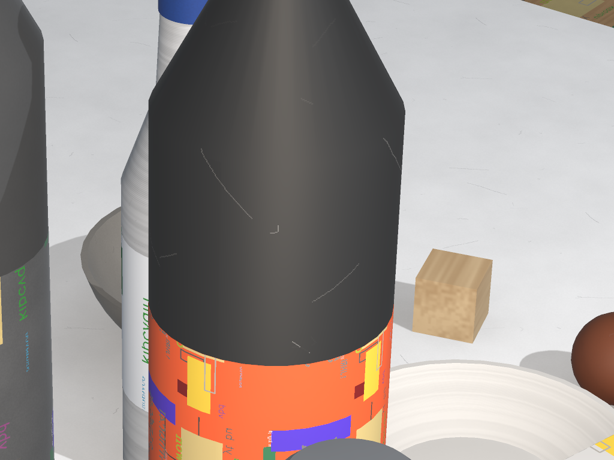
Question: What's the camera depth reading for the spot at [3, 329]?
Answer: 84.6 cm

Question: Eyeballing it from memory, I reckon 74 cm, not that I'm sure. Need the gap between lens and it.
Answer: 84.6 cm

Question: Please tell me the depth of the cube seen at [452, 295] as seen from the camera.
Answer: 108.9 cm

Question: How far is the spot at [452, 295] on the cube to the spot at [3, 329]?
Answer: 30.2 cm

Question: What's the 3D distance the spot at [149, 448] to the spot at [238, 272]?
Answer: 10.6 cm

